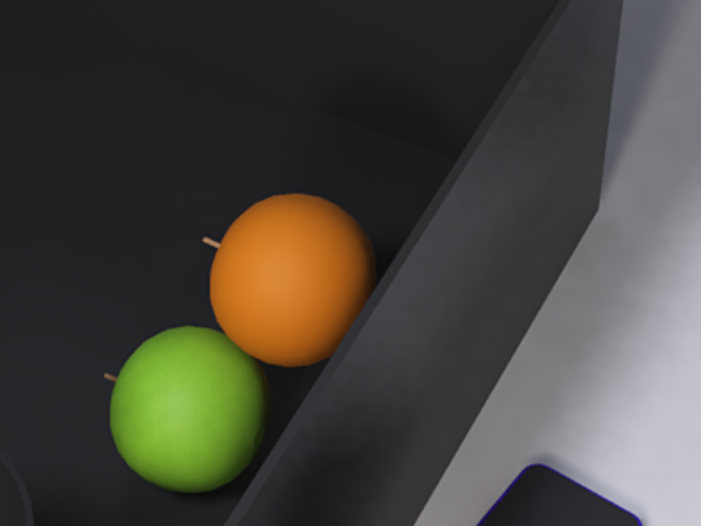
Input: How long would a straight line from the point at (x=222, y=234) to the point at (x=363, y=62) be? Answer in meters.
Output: about 0.12 metres
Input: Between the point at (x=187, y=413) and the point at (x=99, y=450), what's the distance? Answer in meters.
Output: about 0.09 metres
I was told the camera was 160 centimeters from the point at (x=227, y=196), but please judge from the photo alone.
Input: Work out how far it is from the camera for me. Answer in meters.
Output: about 1.47 metres
